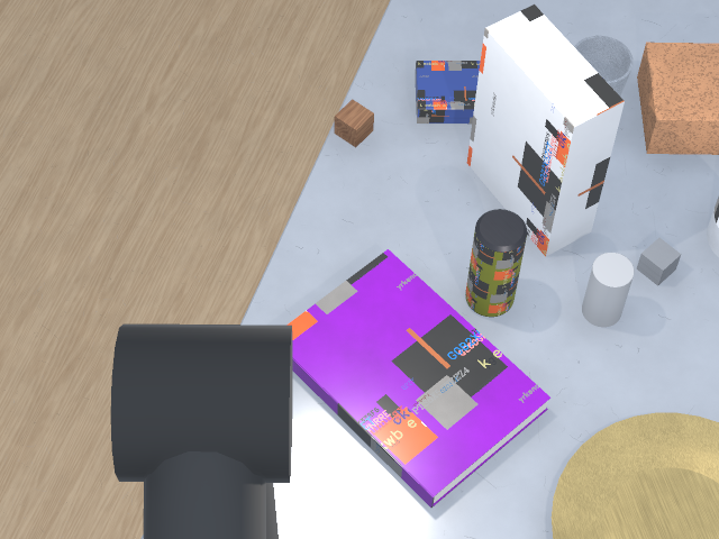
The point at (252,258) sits 285 centimetres from the camera.
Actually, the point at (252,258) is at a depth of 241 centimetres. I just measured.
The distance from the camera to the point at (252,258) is 241 centimetres.
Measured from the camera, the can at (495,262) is 137 centimetres away.
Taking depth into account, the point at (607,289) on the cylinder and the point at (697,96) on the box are 25 centimetres apart.
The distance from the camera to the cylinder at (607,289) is 140 centimetres.
